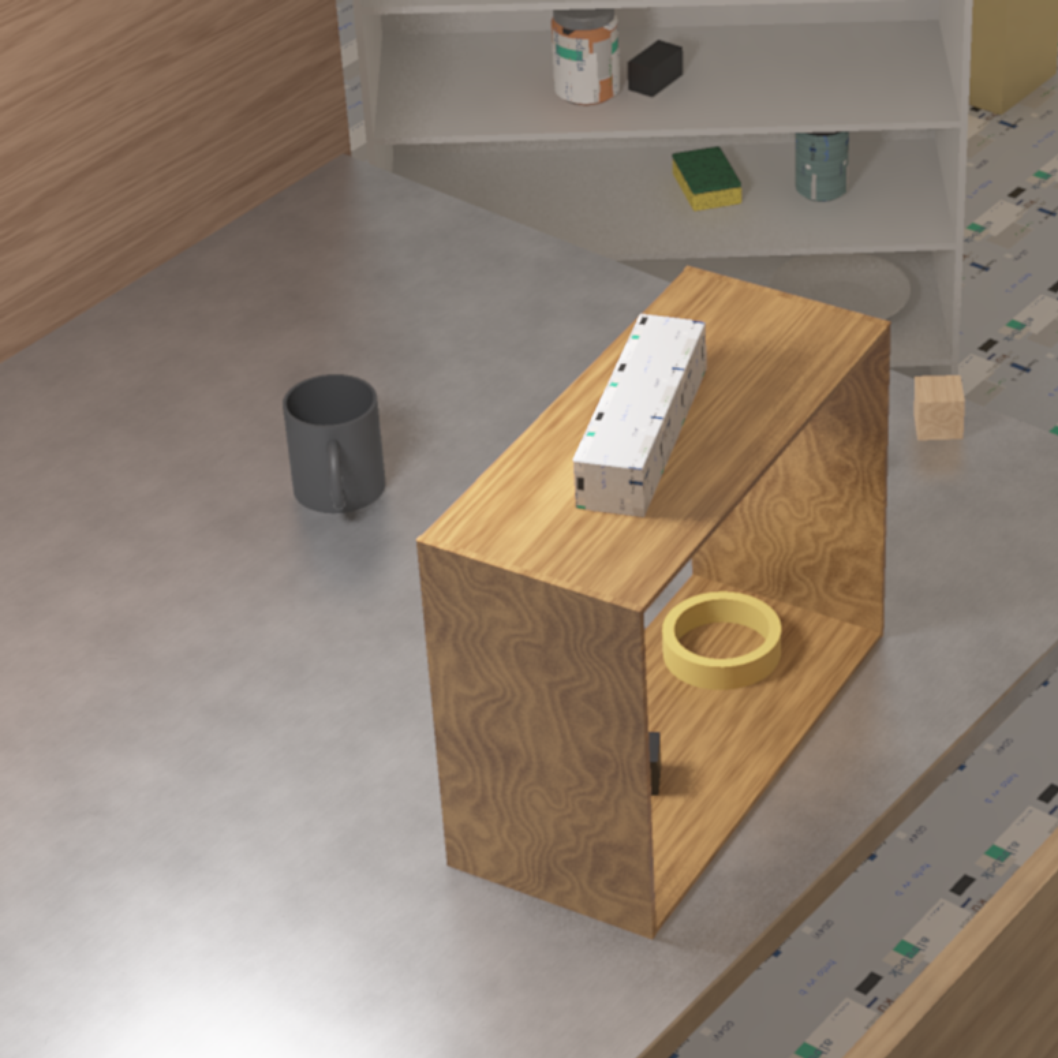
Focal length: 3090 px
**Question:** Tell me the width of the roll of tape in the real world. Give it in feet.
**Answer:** 0.3

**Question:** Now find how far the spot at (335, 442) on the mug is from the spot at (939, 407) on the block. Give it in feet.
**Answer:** 1.7

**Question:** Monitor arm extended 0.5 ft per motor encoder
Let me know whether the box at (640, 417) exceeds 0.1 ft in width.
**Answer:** yes

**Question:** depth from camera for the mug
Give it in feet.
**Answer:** 8.4

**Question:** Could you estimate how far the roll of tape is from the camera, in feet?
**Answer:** 7.9

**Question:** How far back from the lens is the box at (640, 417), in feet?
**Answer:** 7

